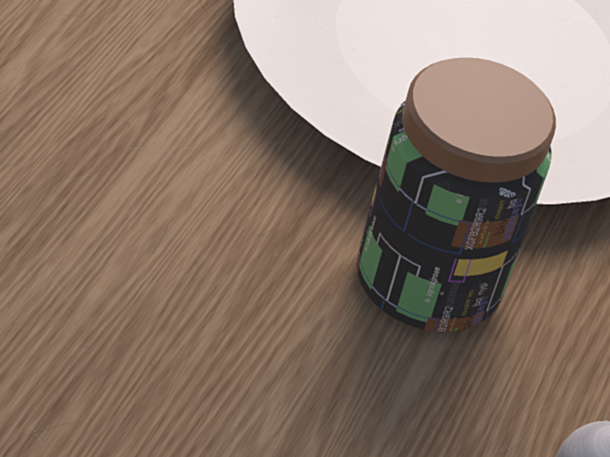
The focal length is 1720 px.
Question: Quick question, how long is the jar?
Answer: About 124 millimeters.

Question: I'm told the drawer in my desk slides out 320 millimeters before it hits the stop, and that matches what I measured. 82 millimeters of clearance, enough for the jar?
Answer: Yep.

